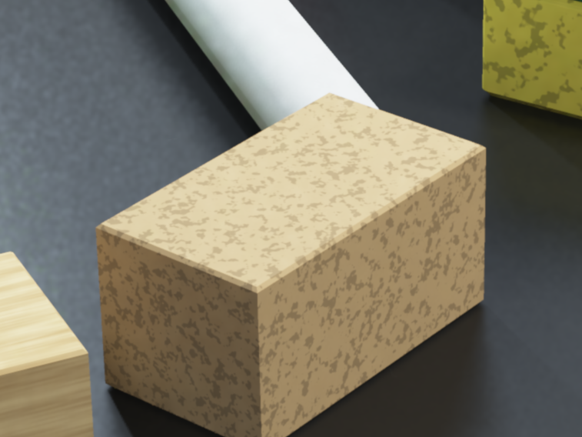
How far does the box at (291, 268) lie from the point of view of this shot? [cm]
56 cm
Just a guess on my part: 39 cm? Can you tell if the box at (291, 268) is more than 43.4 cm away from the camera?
yes
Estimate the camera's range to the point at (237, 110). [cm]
70.5 cm
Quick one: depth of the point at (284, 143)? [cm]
60.6 cm
